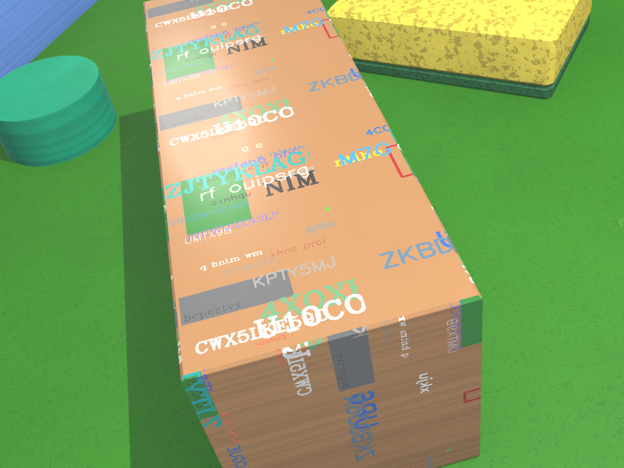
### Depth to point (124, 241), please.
29.9cm

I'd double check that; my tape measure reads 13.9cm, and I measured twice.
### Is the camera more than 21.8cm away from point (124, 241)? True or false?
false

